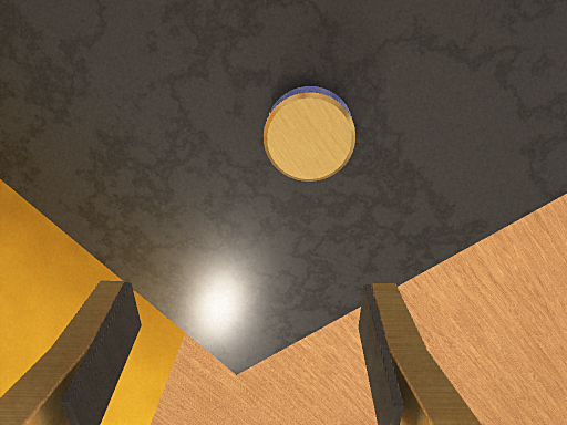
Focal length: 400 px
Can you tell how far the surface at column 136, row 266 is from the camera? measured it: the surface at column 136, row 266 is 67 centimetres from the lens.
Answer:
67 centimetres
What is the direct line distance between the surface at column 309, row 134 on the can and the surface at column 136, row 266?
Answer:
About 37.5 centimetres
